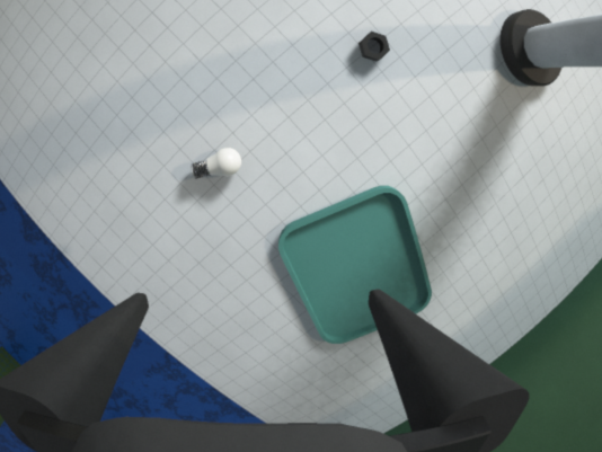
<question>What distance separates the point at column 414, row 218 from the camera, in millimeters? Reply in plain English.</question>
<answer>366 mm, roughly.</answer>
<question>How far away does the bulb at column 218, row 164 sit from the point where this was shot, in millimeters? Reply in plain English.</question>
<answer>Roughly 309 mm from the viewpoint.</answer>
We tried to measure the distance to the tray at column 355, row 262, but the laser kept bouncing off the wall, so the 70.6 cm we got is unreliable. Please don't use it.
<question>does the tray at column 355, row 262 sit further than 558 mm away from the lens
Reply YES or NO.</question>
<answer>NO</answer>
